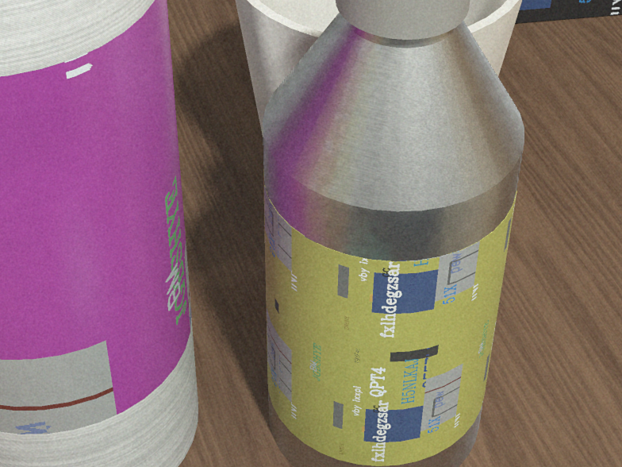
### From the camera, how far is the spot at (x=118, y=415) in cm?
33.5 cm

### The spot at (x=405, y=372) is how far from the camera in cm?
32.8 cm

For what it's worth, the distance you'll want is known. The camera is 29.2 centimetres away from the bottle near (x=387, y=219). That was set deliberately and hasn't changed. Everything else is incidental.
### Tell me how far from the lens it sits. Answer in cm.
29.2 cm

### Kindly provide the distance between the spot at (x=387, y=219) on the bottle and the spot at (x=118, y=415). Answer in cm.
9.4 cm

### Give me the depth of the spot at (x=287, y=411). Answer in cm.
35.8 cm

